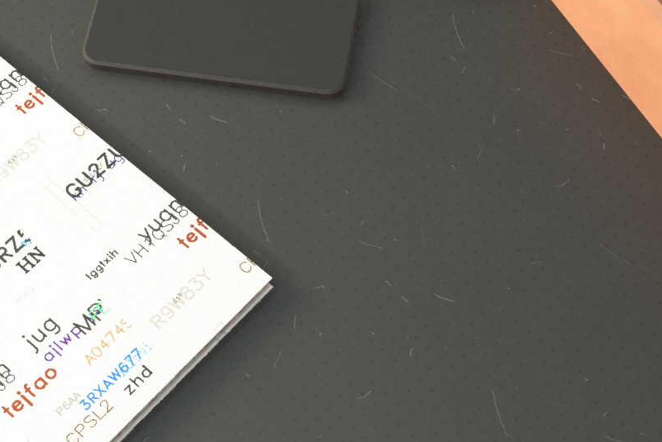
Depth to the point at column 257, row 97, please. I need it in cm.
Approximately 77.6 centimeters
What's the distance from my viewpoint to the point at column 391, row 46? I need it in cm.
Approximately 79 centimeters
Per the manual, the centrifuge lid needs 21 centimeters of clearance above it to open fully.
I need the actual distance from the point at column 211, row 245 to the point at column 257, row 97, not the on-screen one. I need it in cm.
Approximately 9.9 centimeters
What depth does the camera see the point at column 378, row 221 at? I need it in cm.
Approximately 74 centimeters
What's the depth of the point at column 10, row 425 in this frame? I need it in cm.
Approximately 67.9 centimeters
